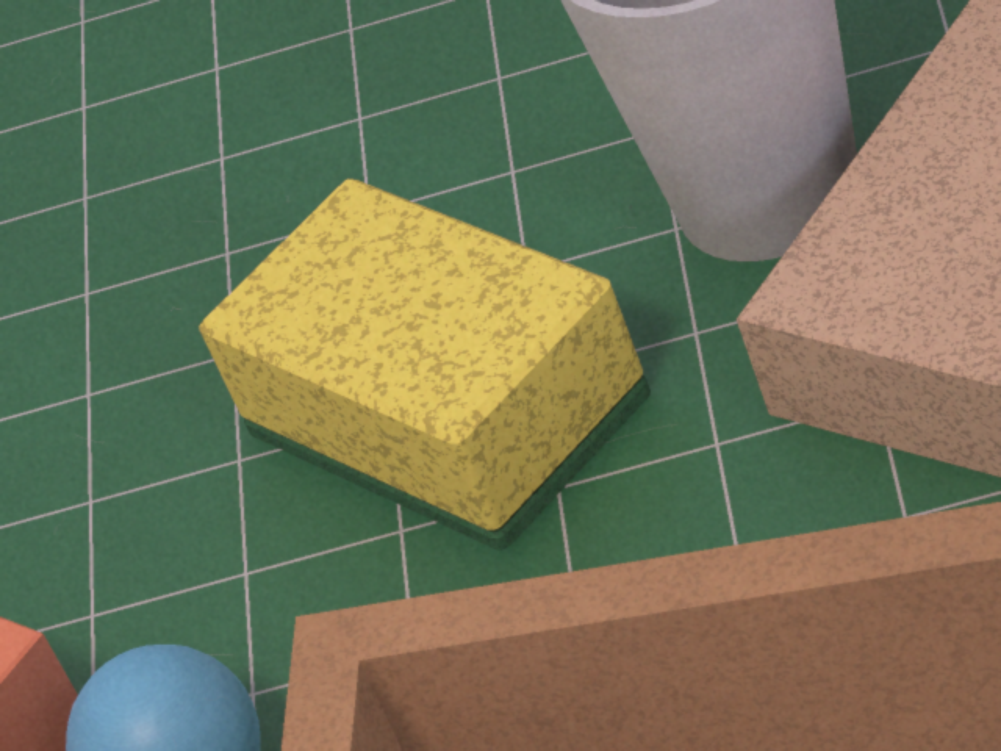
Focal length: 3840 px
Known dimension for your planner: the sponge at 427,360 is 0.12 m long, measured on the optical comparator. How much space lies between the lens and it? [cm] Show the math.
Physical size ≈ 12.0 cm (your figure)
Endpoints: (251, 275), (607, 440)
Apparent size = √((607 − 251)² + (440 − 275)²) = 392 px
Distance = focal length × physical size / apparent size = 3840 × 12.0 / 392 = 117.6 cm
